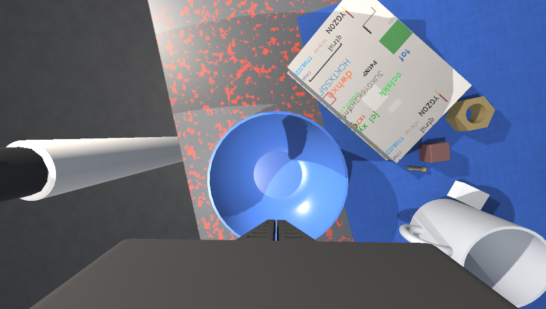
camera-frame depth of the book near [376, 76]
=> Relative to the camera, the book near [376, 76] sits at a depth of 9.8 inches.
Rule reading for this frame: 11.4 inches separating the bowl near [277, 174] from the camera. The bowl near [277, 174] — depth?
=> The camera is separated from the bowl near [277, 174] by 11.4 inches.
